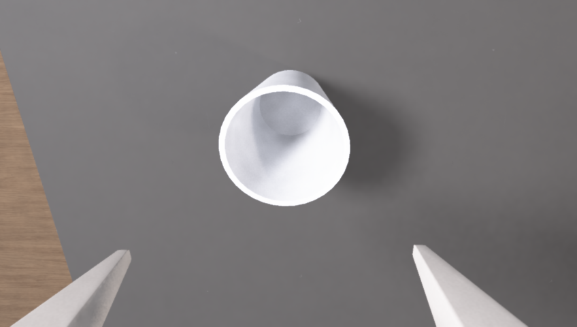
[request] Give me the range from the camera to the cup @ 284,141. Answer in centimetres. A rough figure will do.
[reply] 30
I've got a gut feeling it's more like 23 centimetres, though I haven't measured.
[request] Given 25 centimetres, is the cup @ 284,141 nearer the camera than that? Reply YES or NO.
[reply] NO.
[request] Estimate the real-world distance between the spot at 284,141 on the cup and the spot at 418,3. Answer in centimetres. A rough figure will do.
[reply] 13
